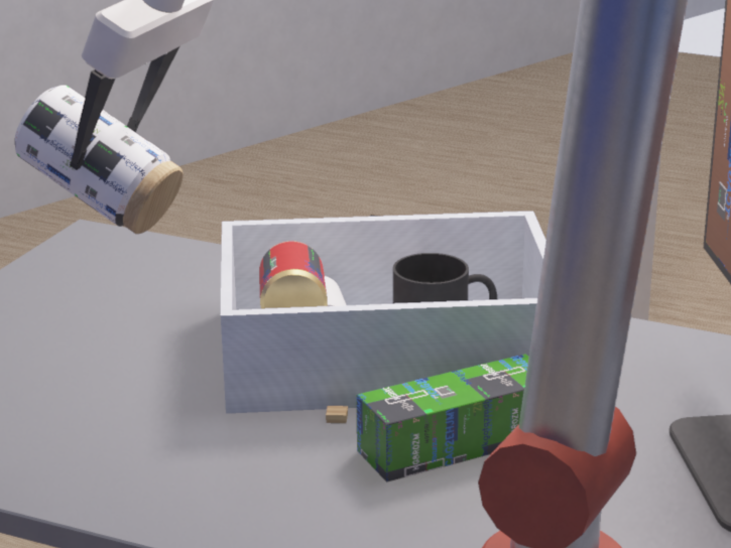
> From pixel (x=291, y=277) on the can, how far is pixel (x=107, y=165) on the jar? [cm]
Somewhere around 32 cm.
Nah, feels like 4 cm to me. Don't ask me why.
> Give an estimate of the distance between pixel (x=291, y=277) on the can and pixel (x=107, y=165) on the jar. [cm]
They're about 32 cm apart.
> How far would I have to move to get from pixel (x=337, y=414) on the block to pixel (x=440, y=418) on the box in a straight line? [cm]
approx 15 cm
